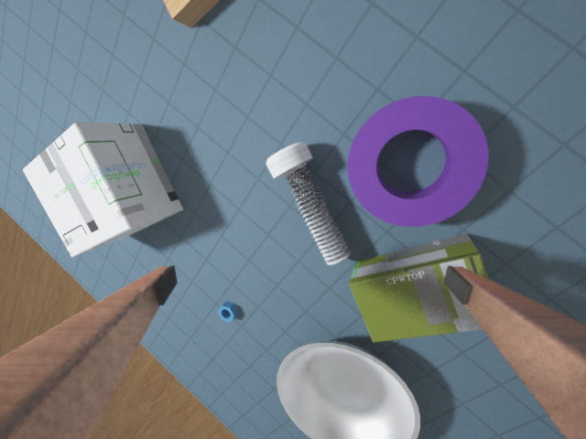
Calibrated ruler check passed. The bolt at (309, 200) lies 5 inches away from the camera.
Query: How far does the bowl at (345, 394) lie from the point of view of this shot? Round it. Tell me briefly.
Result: 7 inches.
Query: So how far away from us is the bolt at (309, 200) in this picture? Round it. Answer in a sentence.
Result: You said it's 5 inches.
